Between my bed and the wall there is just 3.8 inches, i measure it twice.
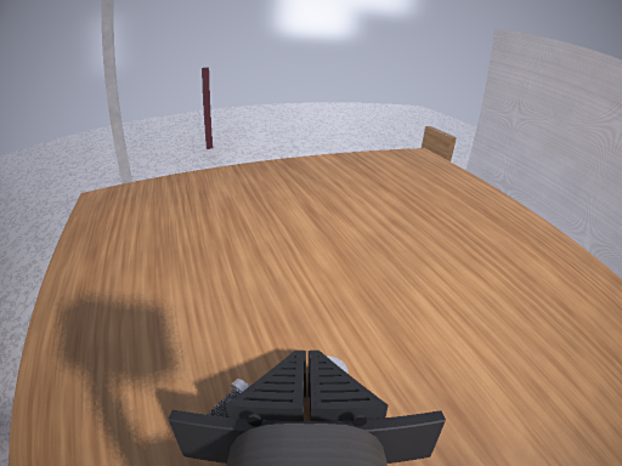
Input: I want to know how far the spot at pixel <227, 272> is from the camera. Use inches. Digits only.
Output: 8.3
